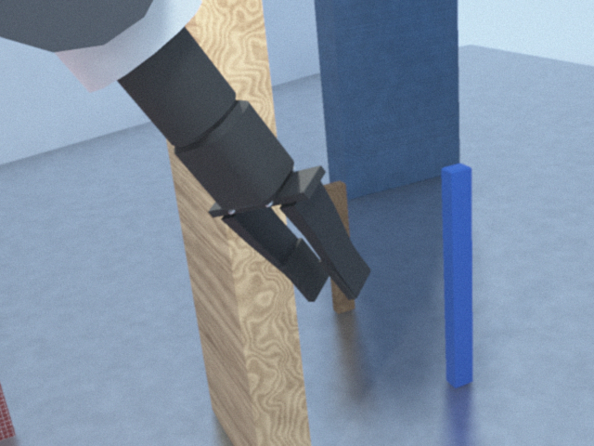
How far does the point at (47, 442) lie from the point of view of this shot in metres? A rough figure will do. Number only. 1.81
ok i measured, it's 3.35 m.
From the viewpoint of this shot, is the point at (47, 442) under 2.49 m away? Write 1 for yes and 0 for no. 0
